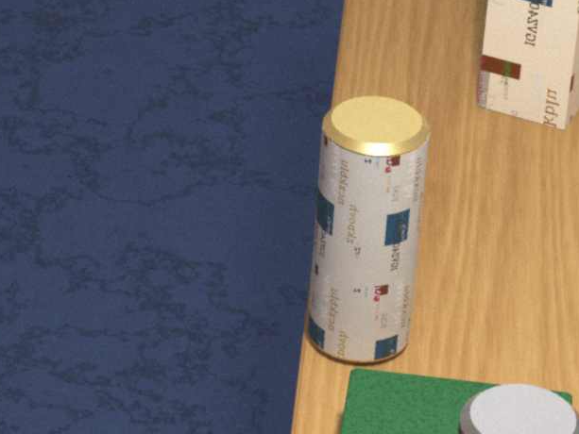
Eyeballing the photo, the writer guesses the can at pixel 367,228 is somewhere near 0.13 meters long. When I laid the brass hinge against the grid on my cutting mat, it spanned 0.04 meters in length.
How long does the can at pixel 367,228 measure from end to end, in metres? ~0.14 meters.
